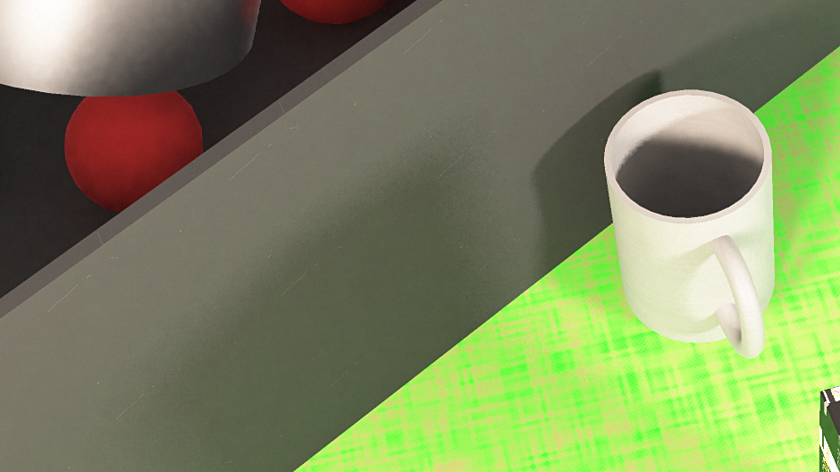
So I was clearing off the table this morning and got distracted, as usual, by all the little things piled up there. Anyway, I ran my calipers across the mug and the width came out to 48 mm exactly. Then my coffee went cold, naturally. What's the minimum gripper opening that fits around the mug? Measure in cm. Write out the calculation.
Physical size ≈ 4.8 cm (from the question)
No estimate is needed, so the answer is 4.8 cm.
